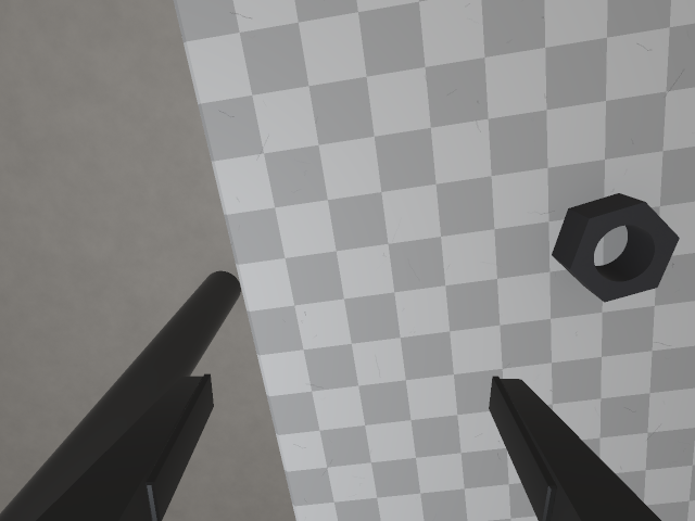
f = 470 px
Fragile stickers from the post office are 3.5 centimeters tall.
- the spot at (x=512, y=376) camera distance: 24 centimeters
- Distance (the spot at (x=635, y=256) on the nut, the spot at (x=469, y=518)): 17 centimeters
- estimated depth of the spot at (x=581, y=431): 25 centimeters
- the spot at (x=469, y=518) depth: 27 centimeters
